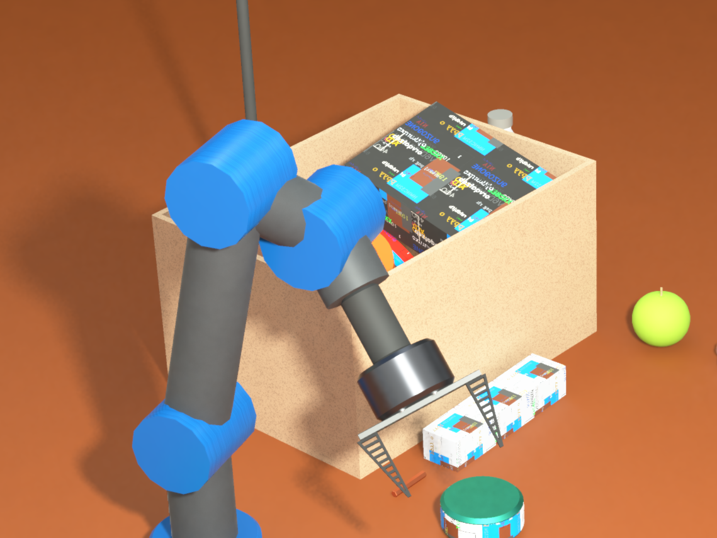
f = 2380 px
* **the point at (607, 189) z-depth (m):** 3.09
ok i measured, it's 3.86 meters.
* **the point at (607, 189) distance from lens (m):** 3.86
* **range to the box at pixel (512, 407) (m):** 3.21
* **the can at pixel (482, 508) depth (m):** 3
